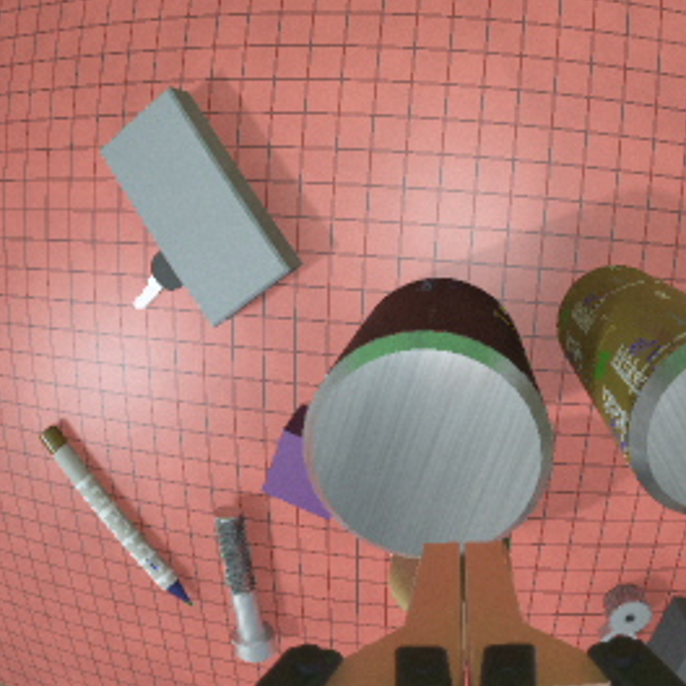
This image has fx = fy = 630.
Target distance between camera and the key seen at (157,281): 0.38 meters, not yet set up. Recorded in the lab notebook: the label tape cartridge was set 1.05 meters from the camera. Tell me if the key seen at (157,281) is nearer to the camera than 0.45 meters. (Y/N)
Y.

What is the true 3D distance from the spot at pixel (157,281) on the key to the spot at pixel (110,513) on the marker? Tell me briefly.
That's roughly 0.13 meters.

